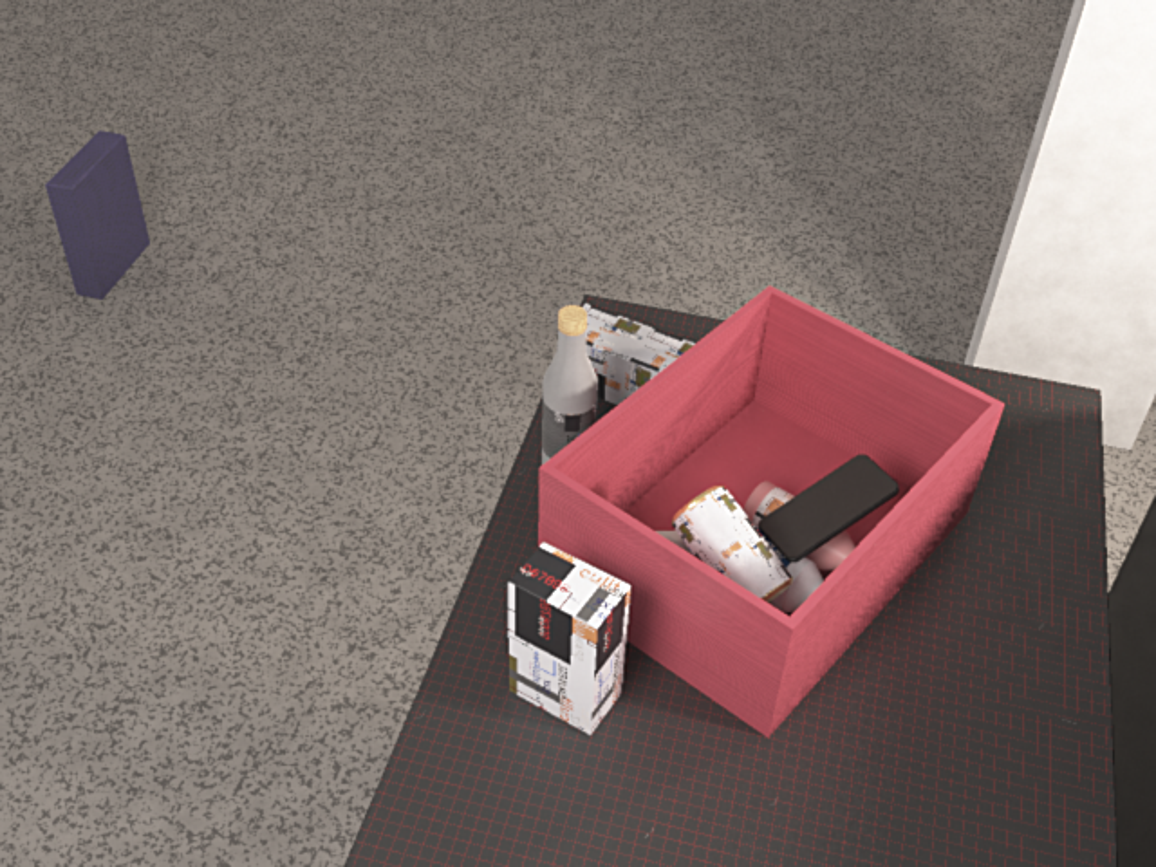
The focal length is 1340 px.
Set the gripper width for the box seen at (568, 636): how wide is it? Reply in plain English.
In reality, the box seen at (568, 636) is 0.4 ft wide.
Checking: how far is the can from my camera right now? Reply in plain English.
In camera coordinates, the can has a depth of 4.3 ft.
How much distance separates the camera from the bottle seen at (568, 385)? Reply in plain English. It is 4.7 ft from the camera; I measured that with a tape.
In camera coordinates, the bottle seen at (568, 385) has a depth of 4.7 ft.
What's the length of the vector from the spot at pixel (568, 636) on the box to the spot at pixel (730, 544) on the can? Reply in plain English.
Straight-line distance, the spot at pixel (568, 636) on the box to the spot at pixel (730, 544) on the can: 0.7 ft.
